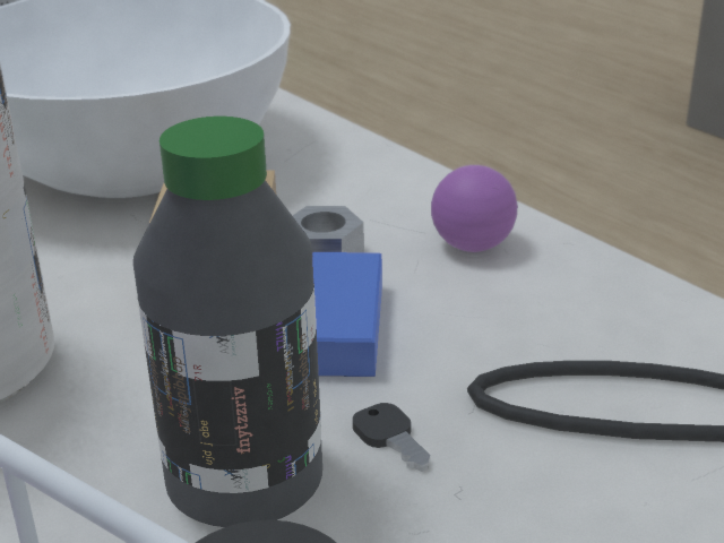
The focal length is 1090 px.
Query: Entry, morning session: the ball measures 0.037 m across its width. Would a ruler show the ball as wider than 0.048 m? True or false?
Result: False
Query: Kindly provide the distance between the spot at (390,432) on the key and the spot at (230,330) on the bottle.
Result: It comes to 0.092 m.
